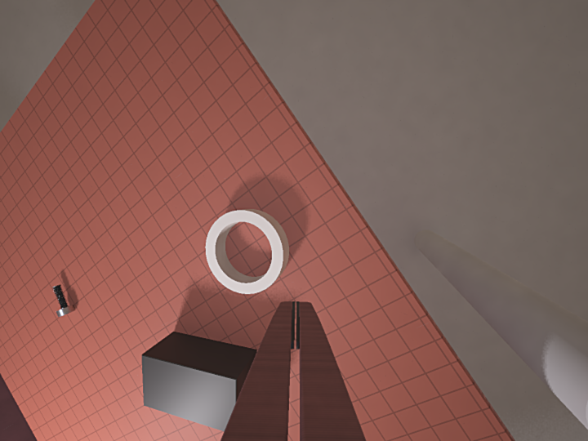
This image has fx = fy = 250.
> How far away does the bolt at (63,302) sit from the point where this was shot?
Looks like 41.7 centimetres.
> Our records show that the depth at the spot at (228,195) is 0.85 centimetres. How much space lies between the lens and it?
About 32.8 centimetres, going by the photo. Is 0.85 centimetres a typo?
